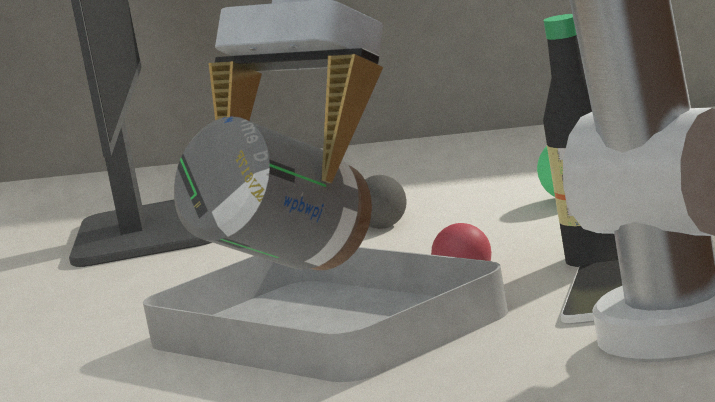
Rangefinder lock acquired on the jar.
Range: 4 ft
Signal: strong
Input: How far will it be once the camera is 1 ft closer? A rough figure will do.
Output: 3 ft.
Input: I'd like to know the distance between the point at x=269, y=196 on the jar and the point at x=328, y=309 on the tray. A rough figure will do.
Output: Approx. 2 ft.
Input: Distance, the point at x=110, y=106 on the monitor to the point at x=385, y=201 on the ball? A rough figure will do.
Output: Approx. 1 ft.
